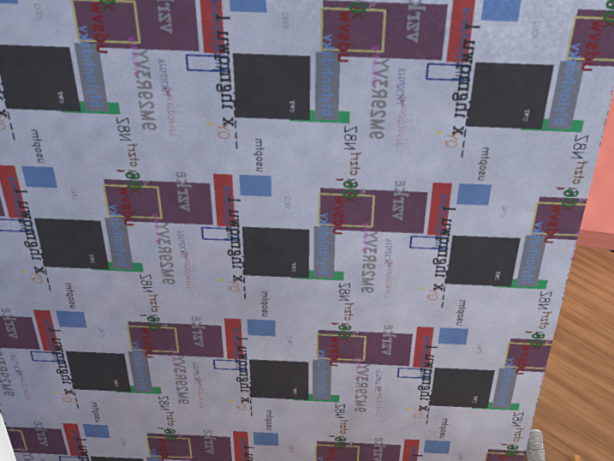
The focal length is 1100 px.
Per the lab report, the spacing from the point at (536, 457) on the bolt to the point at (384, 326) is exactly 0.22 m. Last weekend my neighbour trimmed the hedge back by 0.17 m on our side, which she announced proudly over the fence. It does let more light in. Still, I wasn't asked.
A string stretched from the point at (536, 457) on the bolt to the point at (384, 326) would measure 0.22 m.
